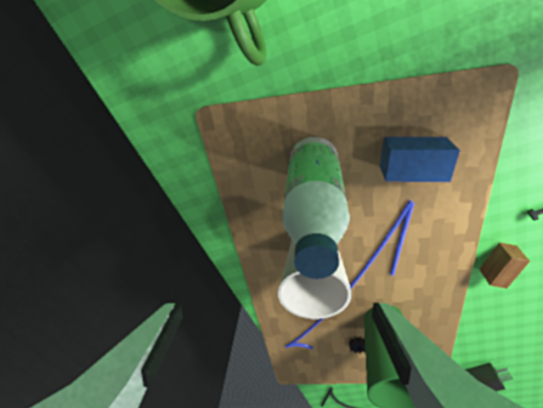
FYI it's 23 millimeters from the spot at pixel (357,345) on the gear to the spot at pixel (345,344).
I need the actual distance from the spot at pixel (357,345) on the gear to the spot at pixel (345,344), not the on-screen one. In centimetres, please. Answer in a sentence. A string stretched from the spot at pixel (357,345) on the gear to the spot at pixel (345,344) would measure 2.3 cm.
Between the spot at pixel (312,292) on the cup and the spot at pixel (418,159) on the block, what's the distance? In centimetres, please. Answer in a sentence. As the crow flies, the spot at pixel (312,292) on the cup to the spot at pixel (418,159) on the block is 17.3 cm.
